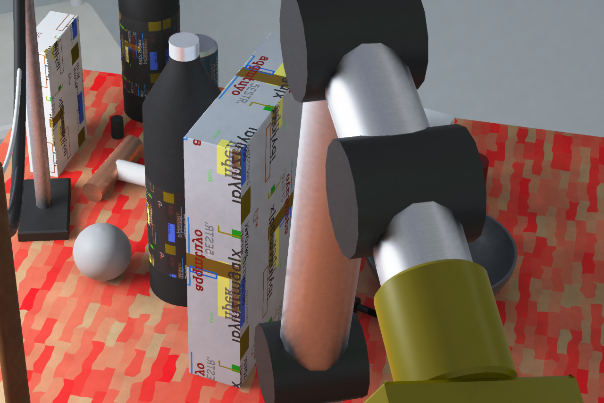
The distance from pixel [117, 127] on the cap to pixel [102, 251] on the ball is 0.29 meters.
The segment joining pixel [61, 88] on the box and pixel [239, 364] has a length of 0.45 meters.
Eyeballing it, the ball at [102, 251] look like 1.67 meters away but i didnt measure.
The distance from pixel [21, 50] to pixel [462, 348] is 0.73 meters.
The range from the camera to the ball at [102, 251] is 1.55 meters.
